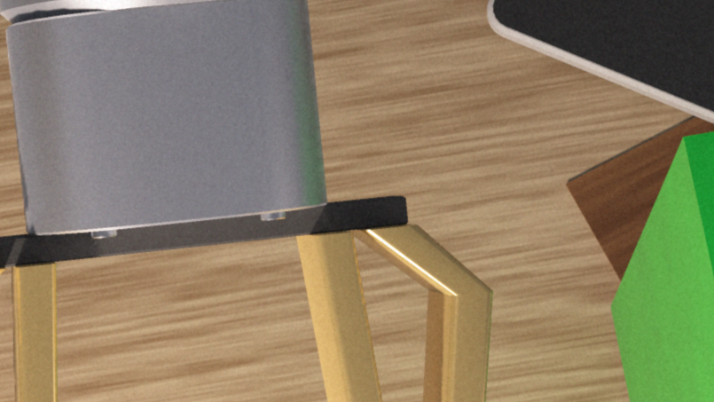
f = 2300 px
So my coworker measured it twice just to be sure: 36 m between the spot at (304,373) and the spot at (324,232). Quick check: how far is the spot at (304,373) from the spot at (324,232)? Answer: About 36.1 cm, going by the photo. Is 36 m a typo?
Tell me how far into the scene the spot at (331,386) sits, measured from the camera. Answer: The spot at (331,386) sits about 48.5 cm away.
